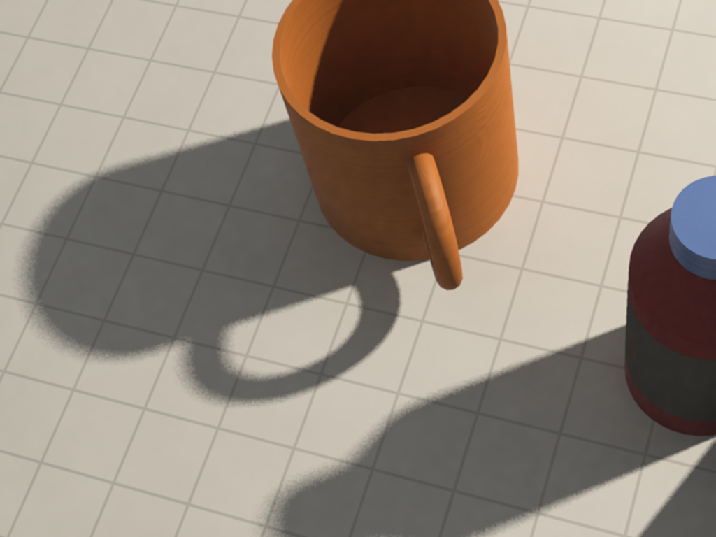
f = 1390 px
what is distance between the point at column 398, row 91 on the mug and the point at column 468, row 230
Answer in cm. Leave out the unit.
8.1
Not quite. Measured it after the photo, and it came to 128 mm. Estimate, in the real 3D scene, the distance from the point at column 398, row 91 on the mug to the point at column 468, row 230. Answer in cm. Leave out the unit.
12.8
